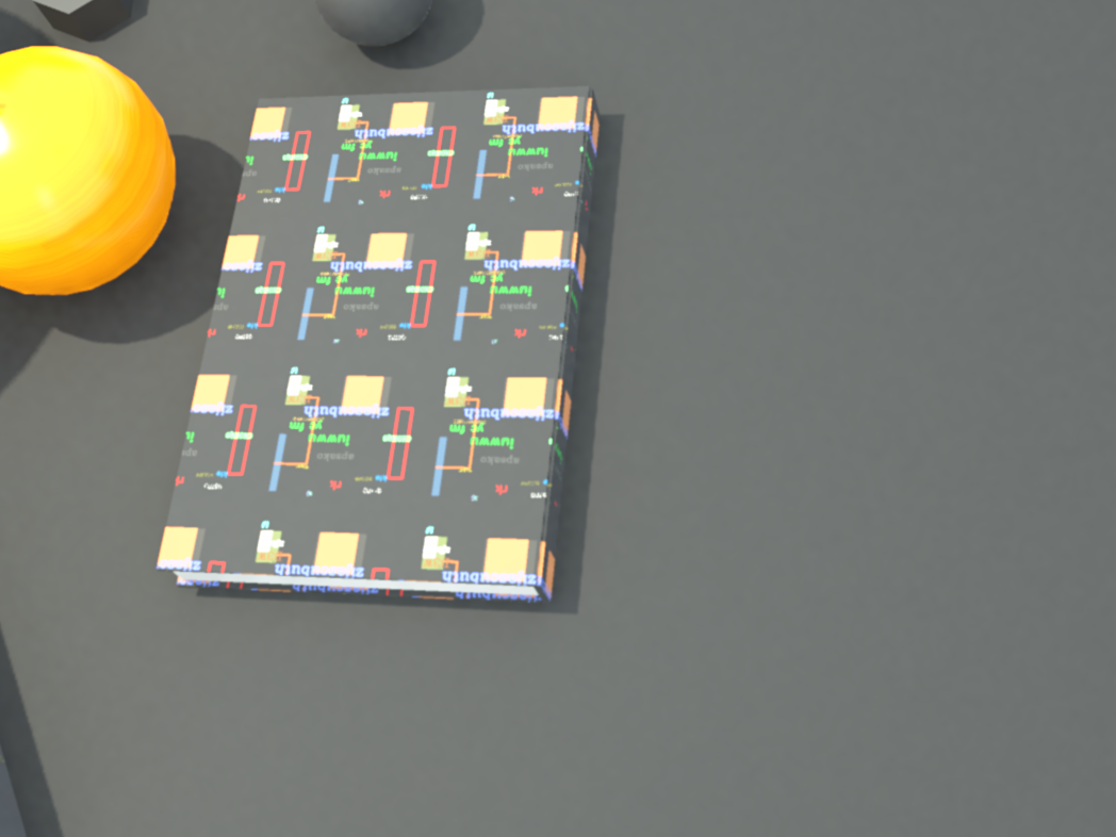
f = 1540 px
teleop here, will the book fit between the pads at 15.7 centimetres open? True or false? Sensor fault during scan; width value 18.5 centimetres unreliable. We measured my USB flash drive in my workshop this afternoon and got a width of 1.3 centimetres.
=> true
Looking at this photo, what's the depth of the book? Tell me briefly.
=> Along the camera's viewing axis, the book is 47.4 centimetres out.
